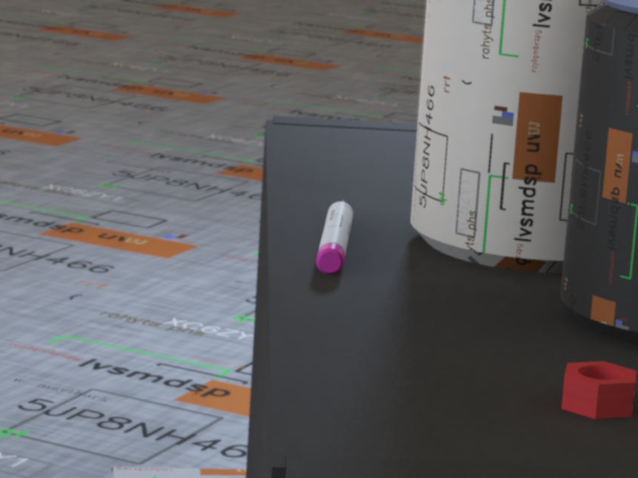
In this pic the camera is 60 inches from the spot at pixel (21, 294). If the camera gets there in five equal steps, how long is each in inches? 12
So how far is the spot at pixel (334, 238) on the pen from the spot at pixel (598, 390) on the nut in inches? 6.5
